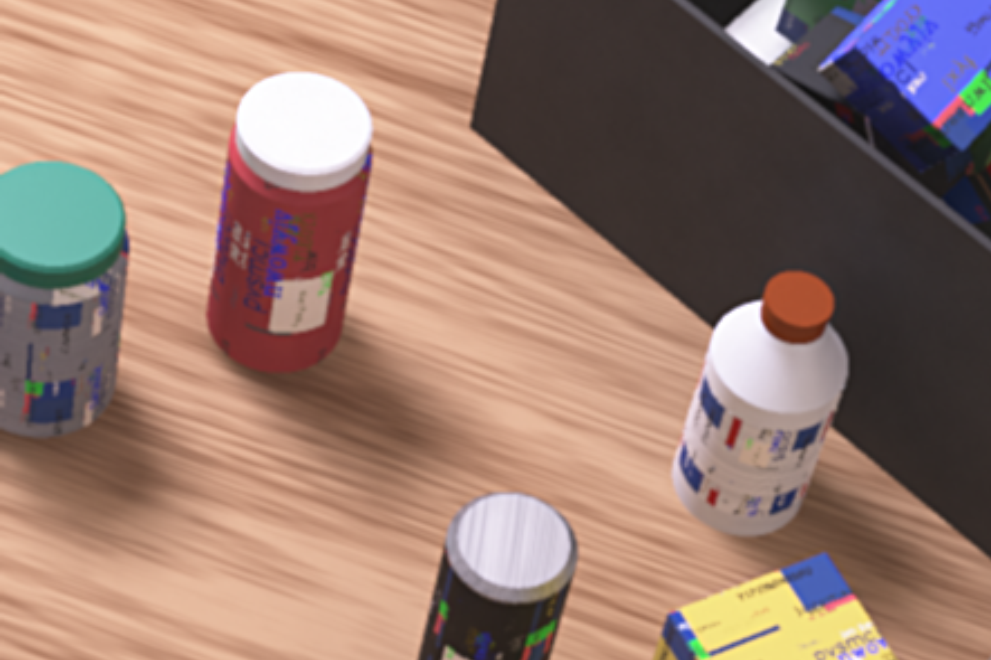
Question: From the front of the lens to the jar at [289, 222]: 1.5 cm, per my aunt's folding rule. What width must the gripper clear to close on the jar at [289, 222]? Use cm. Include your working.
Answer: 1.5 cm can't be right, so I'll go by the picture.
Distance from the camera ≈ 152.2 cm
Edges: (219, 211), (358, 234)
Apparent size = sqrt((358 - 219)^2 + (234 - 211)^2) = 141 px
Focal length ≈ 3500 px
Physical size = distance from the camera * apparent size / focal length = 152.2 * 141 / 3500 = 6.1 cm
